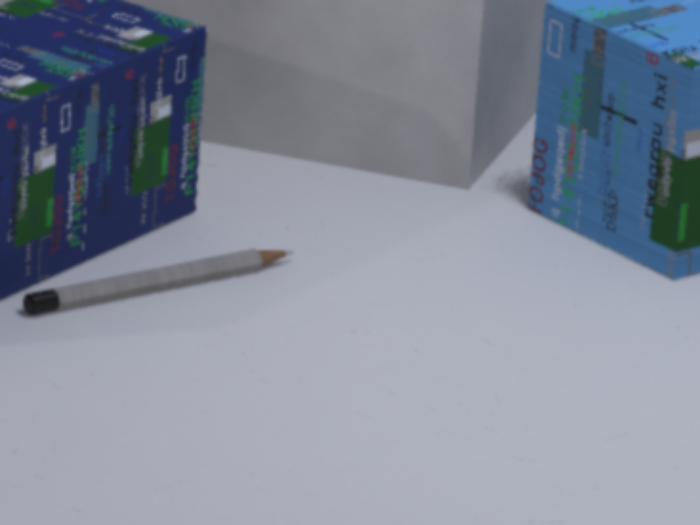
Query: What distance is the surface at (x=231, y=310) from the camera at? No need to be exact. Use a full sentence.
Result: Relative to the camera, the surface at (x=231, y=310) sits at a depth of 201 cm.
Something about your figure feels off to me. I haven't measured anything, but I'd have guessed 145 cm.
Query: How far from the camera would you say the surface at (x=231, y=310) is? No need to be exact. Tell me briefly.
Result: The depth of the surface at (x=231, y=310) is 201 cm.
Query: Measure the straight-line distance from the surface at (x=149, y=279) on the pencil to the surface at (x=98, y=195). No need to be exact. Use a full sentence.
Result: The vector from the surface at (x=149, y=279) on the pencil to the surface at (x=98, y=195) has a length of 4 cm.
